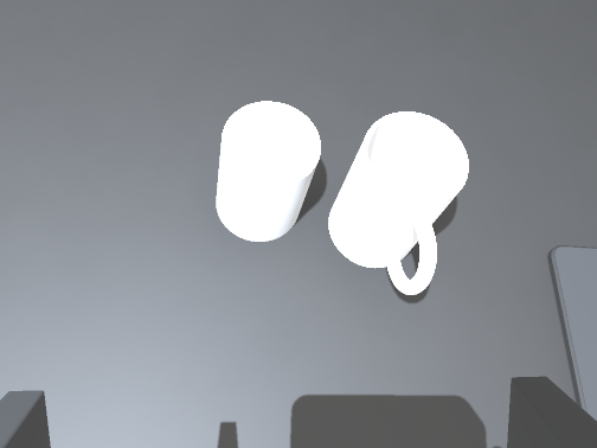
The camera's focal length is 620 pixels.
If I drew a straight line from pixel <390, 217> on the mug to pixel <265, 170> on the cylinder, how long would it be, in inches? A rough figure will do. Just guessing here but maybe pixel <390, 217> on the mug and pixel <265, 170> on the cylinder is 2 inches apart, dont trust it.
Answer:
about 3 inches
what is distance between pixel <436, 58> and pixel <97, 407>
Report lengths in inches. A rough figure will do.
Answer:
about 16 inches
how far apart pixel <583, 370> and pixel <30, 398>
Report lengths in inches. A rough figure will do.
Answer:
about 16 inches
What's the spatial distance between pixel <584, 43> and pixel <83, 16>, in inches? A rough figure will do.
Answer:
about 18 inches
